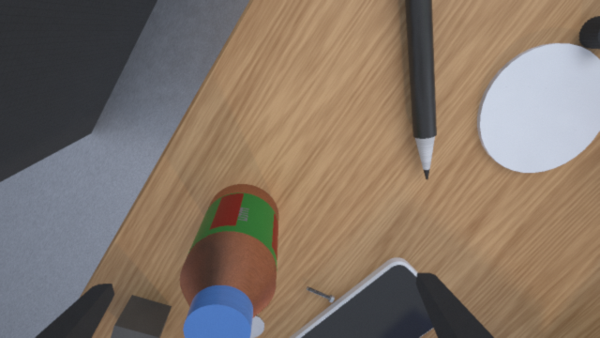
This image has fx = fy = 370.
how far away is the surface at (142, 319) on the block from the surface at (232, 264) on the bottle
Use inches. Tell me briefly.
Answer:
I get 5.5 in.
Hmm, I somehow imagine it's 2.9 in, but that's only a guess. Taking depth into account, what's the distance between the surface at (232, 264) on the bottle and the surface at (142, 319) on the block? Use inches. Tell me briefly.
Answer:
Approximately 5.5 in.
